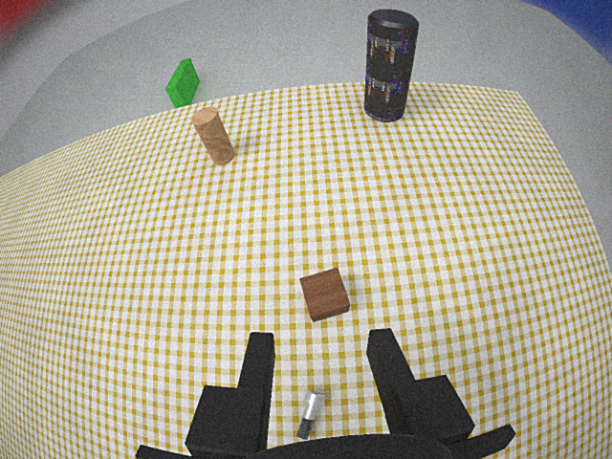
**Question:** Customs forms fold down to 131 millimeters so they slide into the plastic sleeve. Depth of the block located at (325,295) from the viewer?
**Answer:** It's 205 millimeters away.

